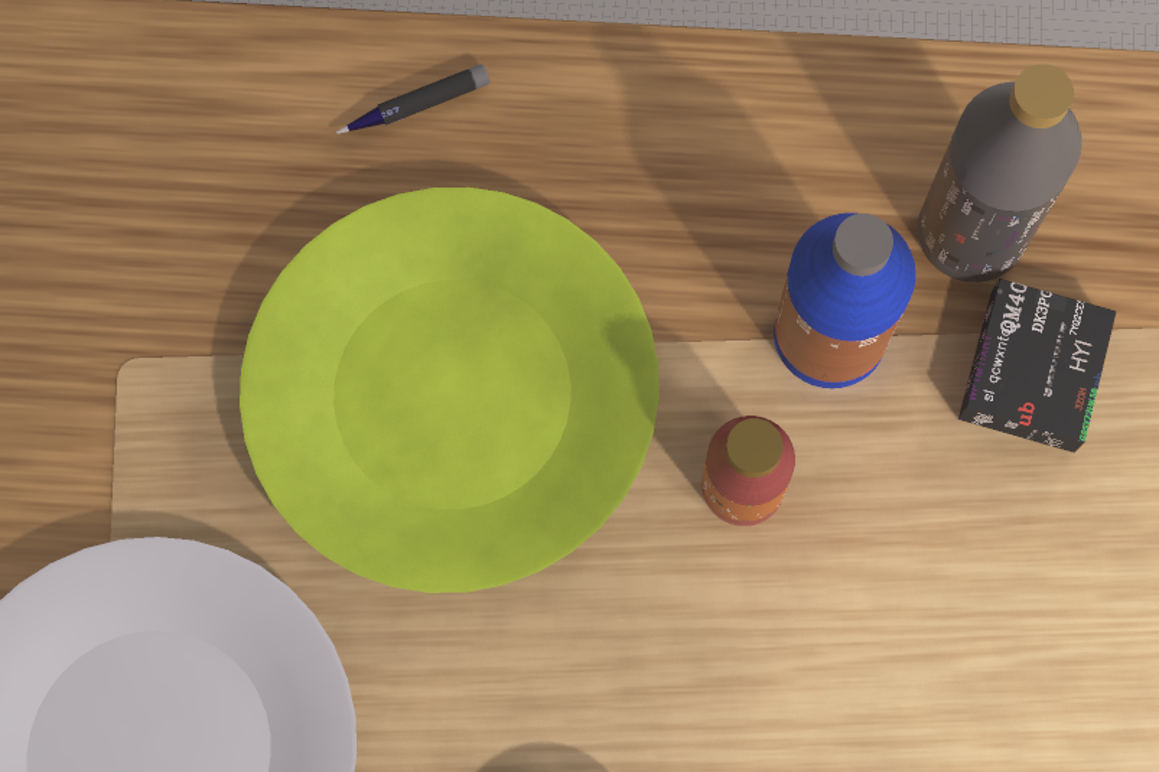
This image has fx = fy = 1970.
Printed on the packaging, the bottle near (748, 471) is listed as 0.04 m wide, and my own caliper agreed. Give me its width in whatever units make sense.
0.04 m

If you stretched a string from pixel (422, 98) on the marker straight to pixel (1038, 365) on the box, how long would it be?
0.35 m

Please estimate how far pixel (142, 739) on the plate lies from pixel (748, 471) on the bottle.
It comes to 0.326 m.

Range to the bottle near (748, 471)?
It's 0.91 m away.

